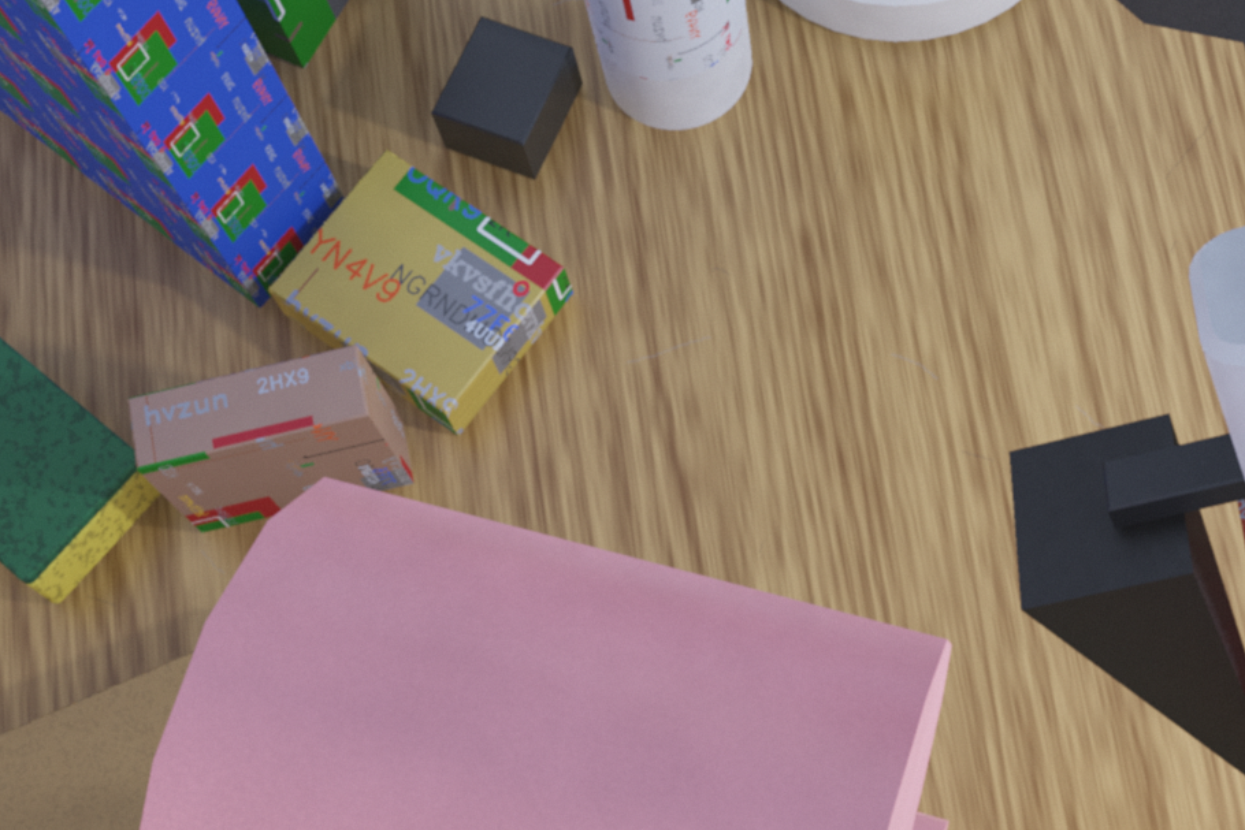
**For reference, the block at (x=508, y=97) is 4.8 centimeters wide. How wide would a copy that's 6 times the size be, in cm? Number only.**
28.8

